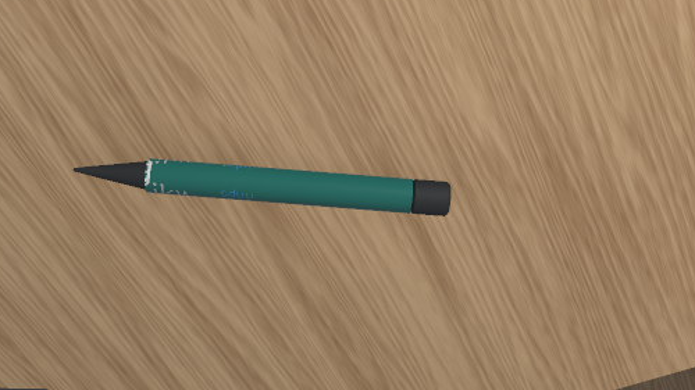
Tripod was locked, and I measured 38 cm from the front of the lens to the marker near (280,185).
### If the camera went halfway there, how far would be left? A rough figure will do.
19 cm

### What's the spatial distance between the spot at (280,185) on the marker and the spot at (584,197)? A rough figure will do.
15 cm

